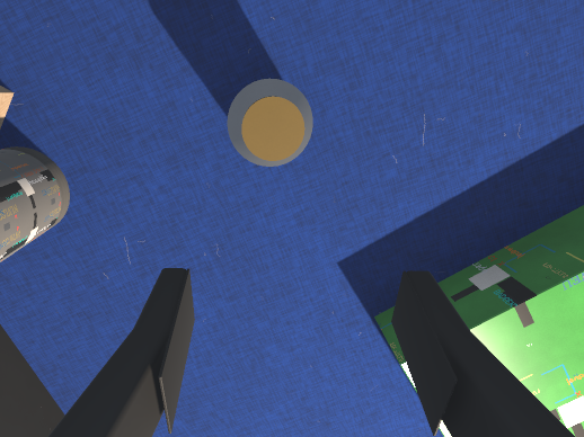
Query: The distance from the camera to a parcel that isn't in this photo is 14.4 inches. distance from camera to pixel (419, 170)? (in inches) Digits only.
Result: 12.9
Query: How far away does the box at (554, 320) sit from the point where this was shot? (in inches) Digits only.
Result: 11.8
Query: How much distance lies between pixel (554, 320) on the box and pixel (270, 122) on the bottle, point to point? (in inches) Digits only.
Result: 9.9
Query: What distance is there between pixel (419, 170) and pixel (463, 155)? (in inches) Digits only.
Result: 1.4
